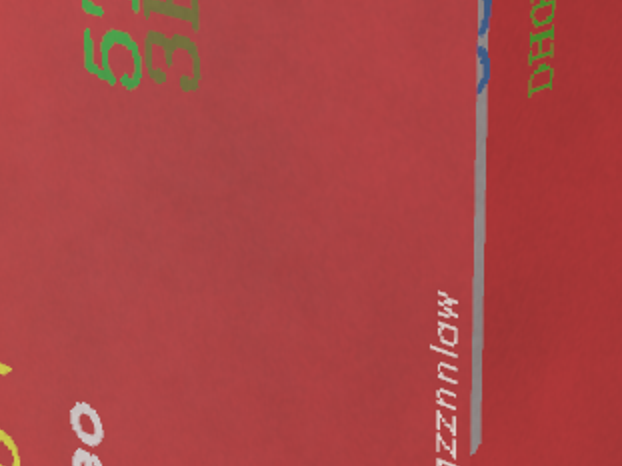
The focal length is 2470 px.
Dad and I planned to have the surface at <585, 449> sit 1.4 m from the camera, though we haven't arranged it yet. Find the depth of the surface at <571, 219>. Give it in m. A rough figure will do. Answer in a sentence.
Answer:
The distance from the camera to the surface at <571, 219> is 0.24 m.
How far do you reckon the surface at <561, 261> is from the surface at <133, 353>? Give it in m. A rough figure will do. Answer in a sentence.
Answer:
The 3D distance between the surface at <561, 261> and the surface at <133, 353> comes to 0.05 m.
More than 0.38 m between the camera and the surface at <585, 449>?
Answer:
no
